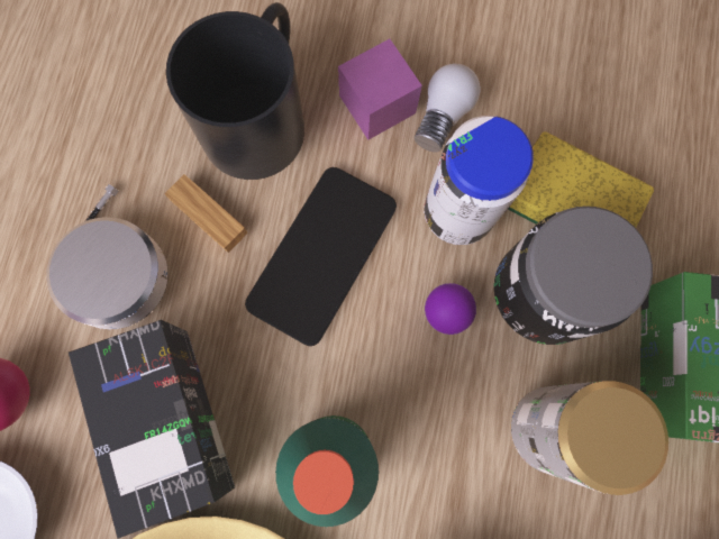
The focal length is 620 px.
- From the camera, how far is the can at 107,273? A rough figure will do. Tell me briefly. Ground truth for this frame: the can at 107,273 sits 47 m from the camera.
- I think there's been a mix-up: it looks like 47 centimeters, not 47 m.
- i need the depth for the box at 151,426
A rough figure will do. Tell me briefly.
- It's 41 centimeters away.
